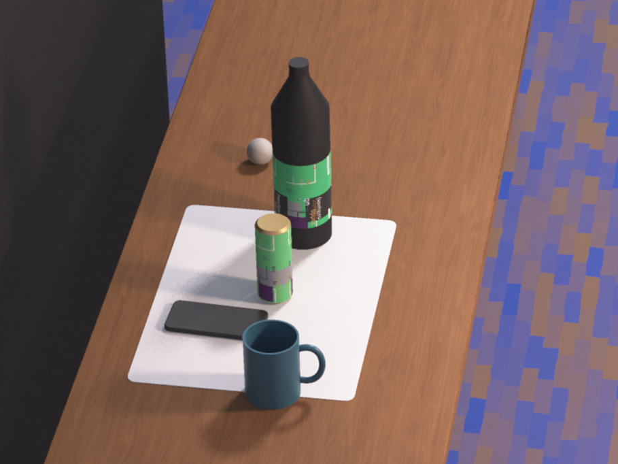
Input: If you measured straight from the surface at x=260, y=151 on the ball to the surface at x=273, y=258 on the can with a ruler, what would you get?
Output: About 0.37 m.
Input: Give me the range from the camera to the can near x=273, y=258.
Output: About 4.18 m.
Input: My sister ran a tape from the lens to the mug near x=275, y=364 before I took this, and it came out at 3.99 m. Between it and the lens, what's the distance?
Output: 3.99 m.
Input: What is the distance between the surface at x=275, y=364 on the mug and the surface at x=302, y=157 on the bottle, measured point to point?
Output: About 0.39 m.
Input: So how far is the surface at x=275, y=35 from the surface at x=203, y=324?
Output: About 0.82 m.
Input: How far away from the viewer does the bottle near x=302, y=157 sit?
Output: About 4.25 m.
